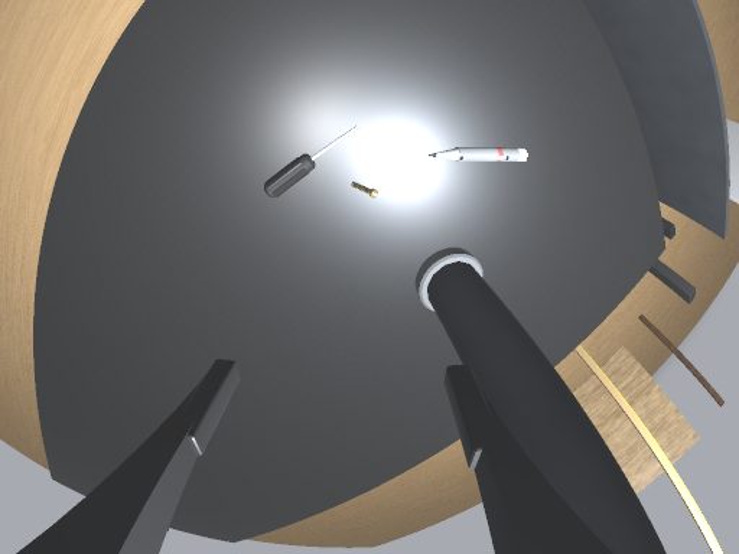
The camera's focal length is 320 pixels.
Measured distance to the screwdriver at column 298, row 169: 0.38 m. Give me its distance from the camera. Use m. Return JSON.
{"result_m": 0.38}

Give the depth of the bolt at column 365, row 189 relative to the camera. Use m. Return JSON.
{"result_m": 0.428}

